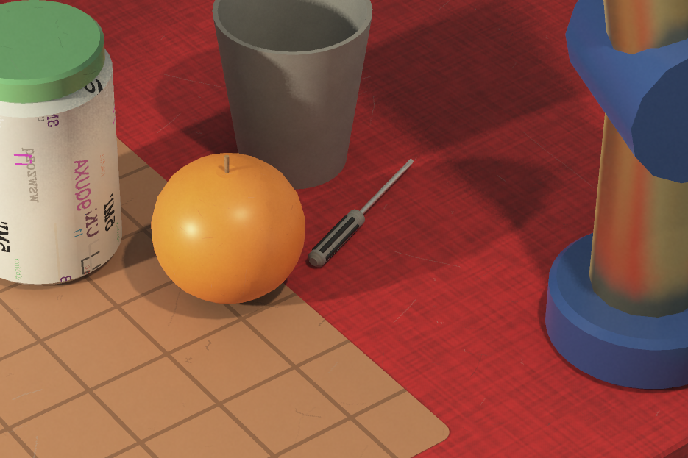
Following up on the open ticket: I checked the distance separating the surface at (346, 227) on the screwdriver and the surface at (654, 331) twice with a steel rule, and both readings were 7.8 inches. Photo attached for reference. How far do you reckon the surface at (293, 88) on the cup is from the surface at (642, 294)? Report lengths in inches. 9.2 inches
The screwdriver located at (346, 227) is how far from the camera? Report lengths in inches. 51.9 inches
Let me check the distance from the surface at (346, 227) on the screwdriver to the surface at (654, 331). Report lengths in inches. 7.8 inches
